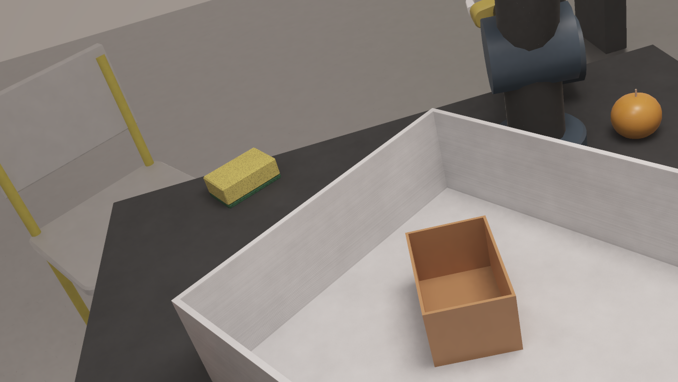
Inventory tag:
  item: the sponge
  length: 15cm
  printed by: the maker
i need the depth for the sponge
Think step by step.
Real span = 15.0 cm (from the question)
Edges: (211, 195), (275, 158)
Span in the image = √((275 - 211)² + (195 - 158)²) = 74 px
Focal length ≈ 700 px
Distance = focal length × real span / span in the image = 700 × 15.0 / 74 = 141.9 cm
